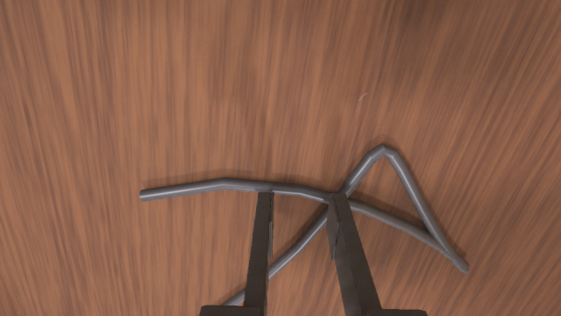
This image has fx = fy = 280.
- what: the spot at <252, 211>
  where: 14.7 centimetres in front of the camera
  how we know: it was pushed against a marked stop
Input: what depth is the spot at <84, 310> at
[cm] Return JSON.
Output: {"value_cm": 17.8}
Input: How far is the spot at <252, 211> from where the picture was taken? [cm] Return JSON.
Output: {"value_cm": 14.7}
